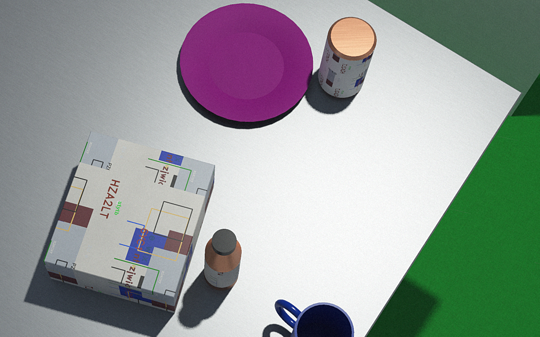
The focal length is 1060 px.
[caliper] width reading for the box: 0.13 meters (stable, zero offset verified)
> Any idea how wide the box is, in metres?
0.13 meters
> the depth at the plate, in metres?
1.14 meters
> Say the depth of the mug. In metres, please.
1.02 meters
